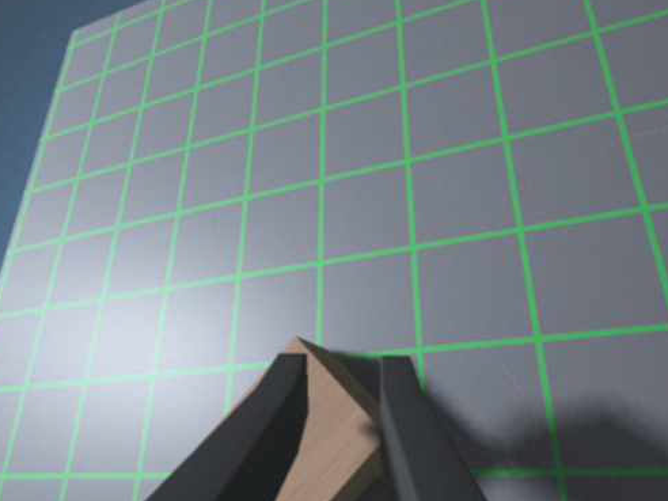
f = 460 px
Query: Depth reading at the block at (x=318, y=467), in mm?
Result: 148 millimetres
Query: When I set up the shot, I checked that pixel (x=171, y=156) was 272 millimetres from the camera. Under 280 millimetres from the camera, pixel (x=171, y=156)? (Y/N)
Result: Y
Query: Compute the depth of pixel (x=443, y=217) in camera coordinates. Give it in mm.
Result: 185 millimetres
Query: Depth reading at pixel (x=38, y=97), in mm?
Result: 2117 millimetres
